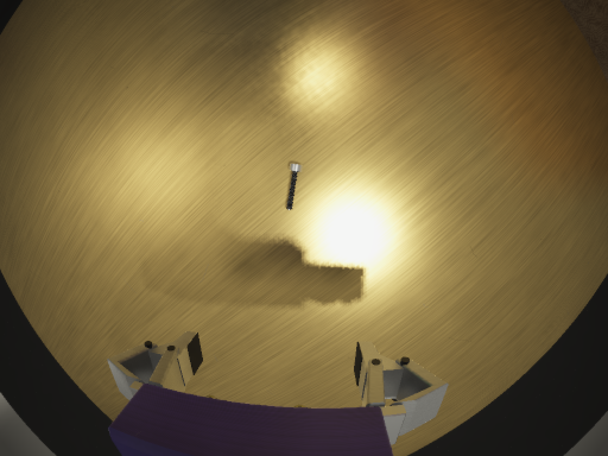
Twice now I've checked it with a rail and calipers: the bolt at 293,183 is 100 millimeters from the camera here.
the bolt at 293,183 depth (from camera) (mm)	100
